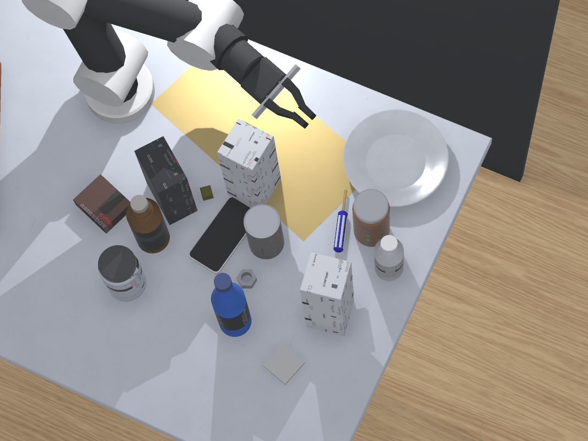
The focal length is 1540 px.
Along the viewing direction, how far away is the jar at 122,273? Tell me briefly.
In camera coordinates, the jar at 122,273 has a depth of 2.75 m.

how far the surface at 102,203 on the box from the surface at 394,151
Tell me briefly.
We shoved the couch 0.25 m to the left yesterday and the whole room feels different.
The surface at 102,203 on the box and the surface at 394,151 are 0.56 m apart.

